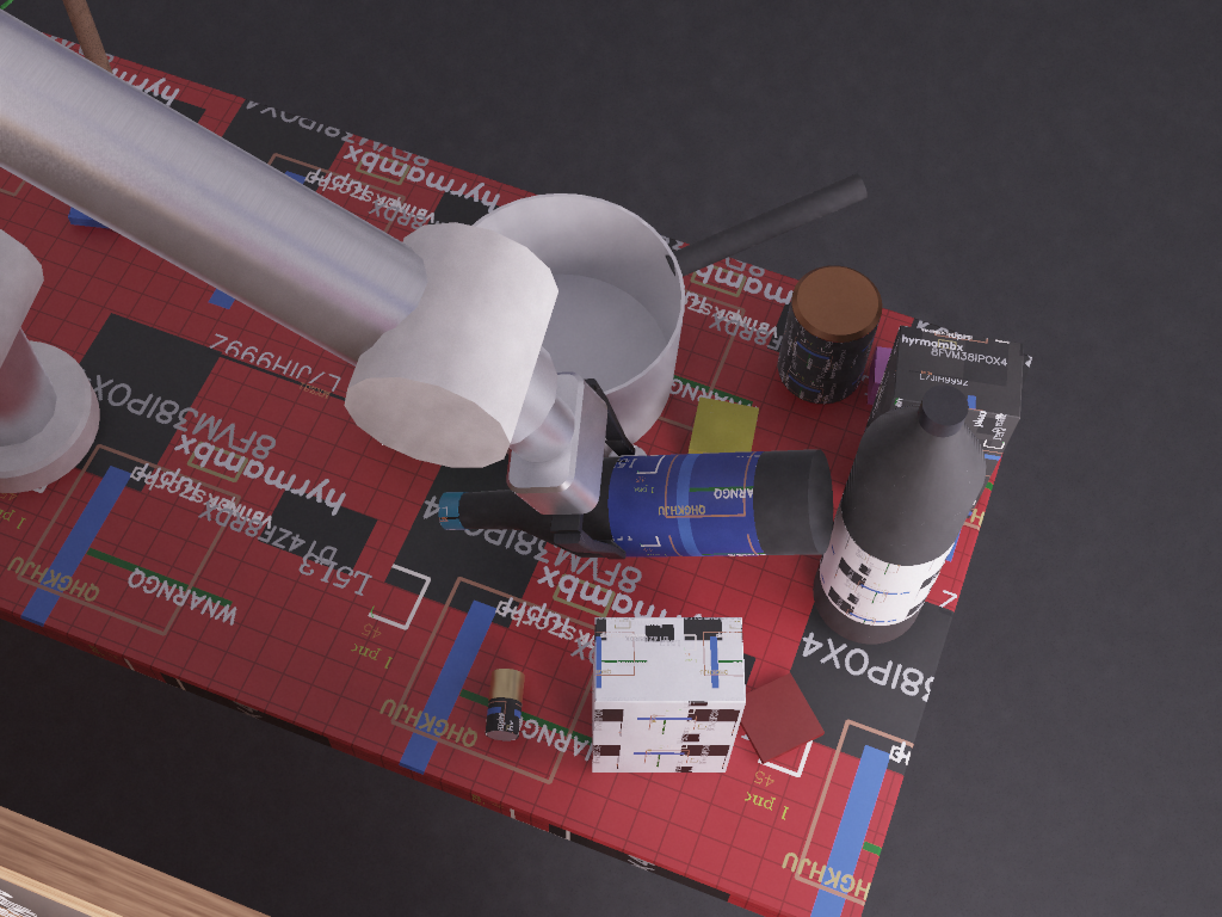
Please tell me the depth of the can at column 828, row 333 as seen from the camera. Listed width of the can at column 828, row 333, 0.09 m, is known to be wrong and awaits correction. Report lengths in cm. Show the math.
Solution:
True size ≈ 7.1 cm
Edges: (787, 321), (870, 348)
Size in pixels = √((870 - 787)² + (348 - 321)²) = 87 px
Focal length ≈ 1620 px
Distance = focal length · true size / size in pixels = 1620 · 7.1 / 87 = 132.2 cm
